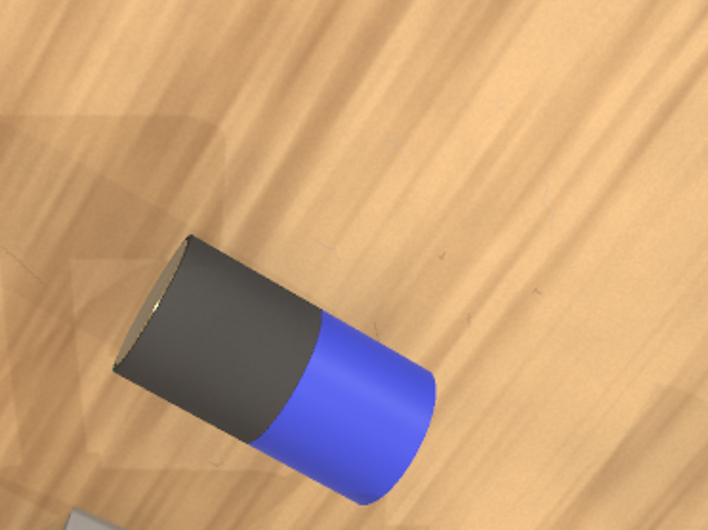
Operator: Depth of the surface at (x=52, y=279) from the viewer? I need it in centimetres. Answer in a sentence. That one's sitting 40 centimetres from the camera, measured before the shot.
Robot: It's 40 cm away.
